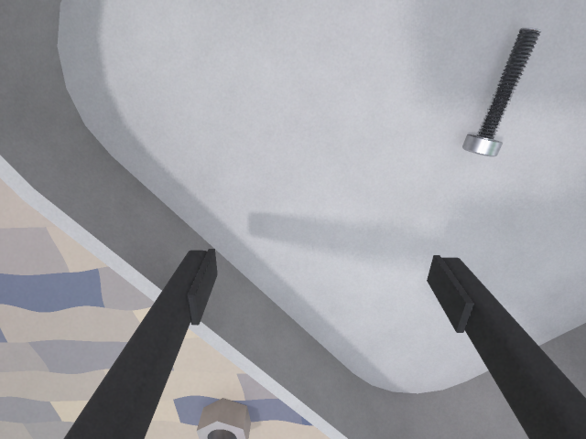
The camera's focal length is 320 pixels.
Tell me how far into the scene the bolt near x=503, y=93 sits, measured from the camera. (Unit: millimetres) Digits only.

103

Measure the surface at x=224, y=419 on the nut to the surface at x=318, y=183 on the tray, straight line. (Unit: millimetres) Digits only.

138

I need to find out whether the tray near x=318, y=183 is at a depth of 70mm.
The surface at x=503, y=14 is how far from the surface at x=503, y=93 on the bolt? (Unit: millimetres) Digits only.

24

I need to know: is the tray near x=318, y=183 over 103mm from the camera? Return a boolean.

True

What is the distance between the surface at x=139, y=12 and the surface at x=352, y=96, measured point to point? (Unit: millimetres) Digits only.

74

